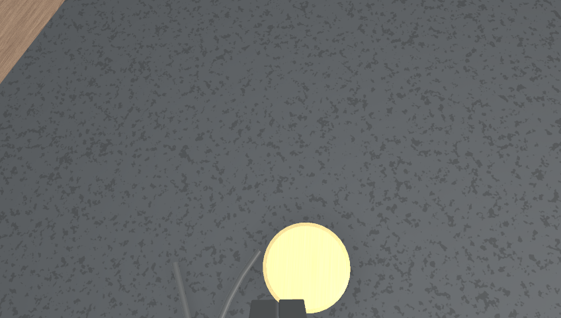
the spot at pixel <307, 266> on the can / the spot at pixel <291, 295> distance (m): 0.03
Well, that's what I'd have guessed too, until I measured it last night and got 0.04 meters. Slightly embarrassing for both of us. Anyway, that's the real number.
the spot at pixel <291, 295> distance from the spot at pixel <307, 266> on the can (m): 0.04
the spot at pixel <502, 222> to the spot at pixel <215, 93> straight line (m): 0.467
